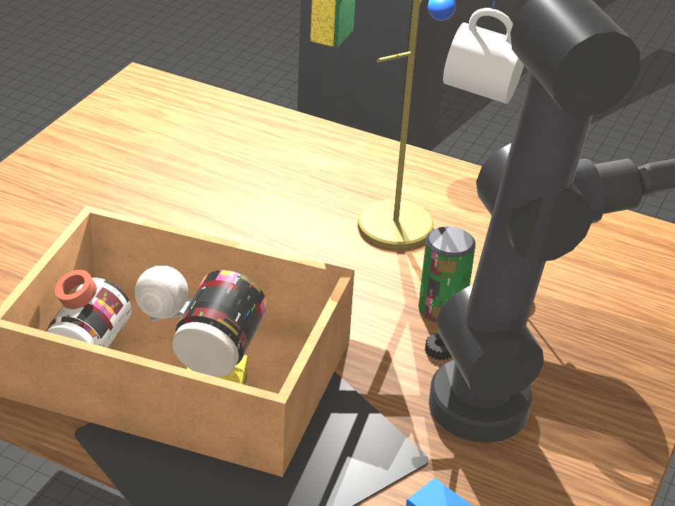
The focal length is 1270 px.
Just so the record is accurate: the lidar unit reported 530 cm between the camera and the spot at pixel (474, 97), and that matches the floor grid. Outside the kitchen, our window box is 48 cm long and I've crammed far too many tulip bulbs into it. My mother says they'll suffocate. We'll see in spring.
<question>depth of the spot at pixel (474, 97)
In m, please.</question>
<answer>5.3</answer>
